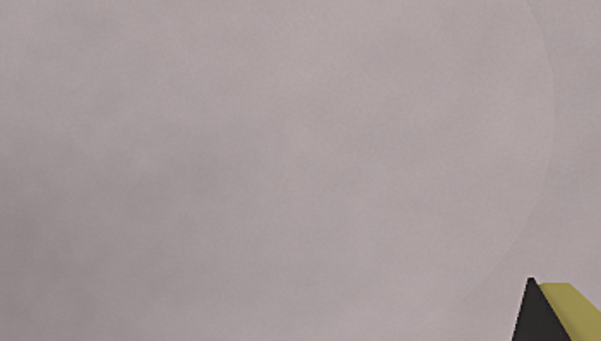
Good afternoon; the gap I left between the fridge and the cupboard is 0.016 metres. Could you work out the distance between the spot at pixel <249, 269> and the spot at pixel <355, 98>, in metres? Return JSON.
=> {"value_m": 0.064}
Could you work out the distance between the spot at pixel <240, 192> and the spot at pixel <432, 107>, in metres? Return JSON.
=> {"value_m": 0.059}
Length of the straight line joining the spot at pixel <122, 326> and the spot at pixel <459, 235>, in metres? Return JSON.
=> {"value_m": 0.111}
